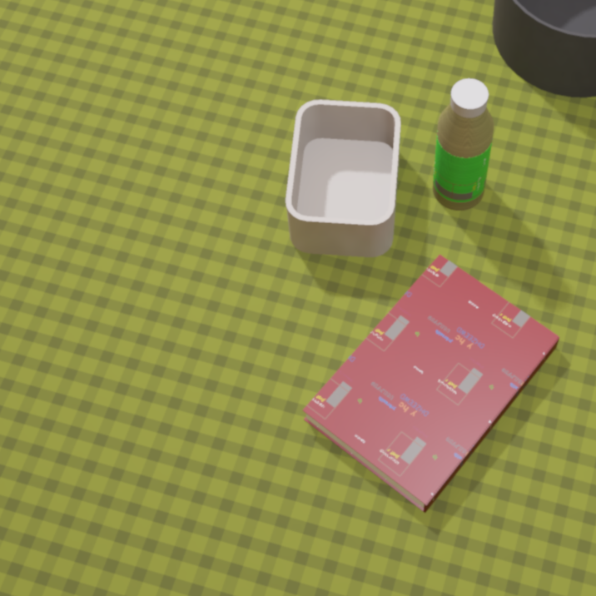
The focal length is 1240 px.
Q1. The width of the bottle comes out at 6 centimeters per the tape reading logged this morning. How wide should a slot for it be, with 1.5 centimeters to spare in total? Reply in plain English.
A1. It works out to 7.5 centimeters.

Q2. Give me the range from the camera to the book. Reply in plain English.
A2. 134.1 centimeters from the camera.

